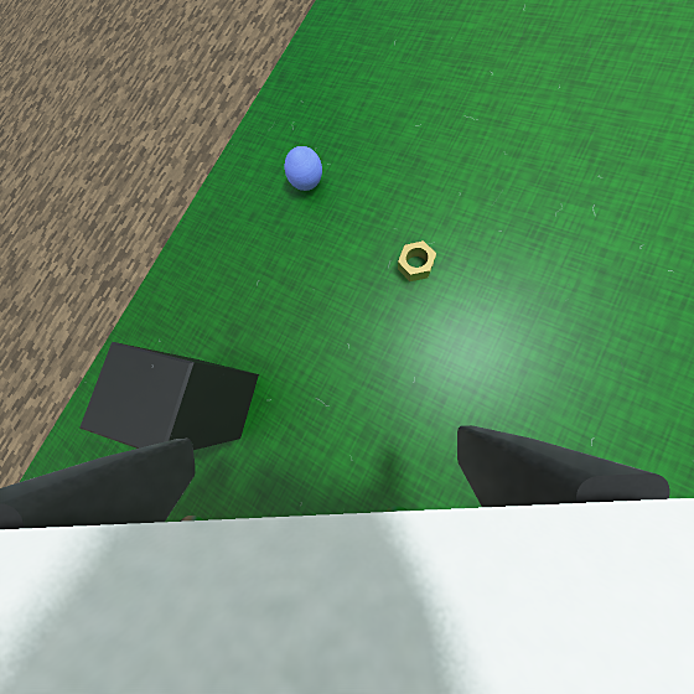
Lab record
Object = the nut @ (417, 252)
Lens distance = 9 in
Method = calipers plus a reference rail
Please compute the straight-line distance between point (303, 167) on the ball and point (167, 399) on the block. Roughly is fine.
Approx. 8 in.
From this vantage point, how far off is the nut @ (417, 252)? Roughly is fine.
9 in.
